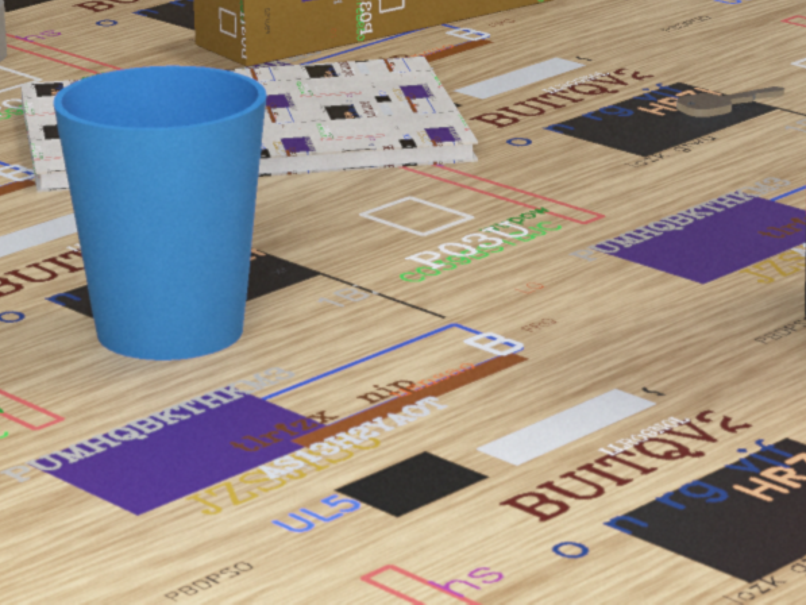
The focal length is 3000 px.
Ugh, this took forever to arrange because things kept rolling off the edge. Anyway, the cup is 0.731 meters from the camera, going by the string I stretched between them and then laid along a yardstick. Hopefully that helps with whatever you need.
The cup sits 0.731 meters from the camera.
